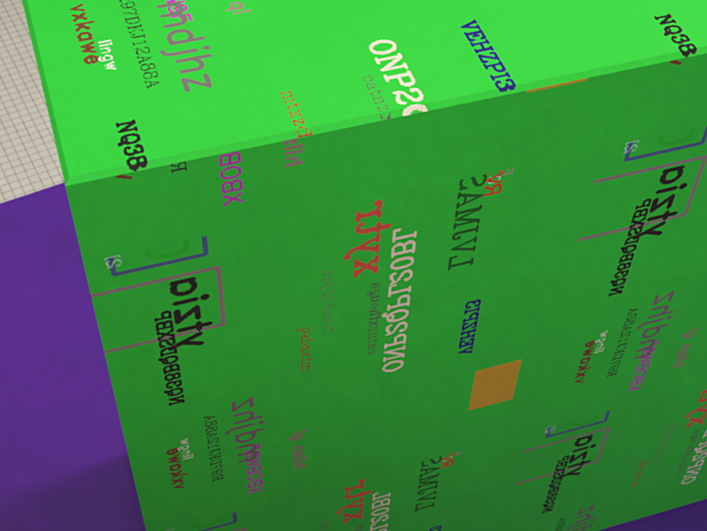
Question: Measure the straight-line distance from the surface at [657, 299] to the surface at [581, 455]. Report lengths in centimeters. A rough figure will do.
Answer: 6

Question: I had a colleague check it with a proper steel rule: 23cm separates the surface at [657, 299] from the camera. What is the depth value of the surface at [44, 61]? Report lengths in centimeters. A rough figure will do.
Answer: 17

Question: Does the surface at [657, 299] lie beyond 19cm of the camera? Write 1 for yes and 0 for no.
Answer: 1

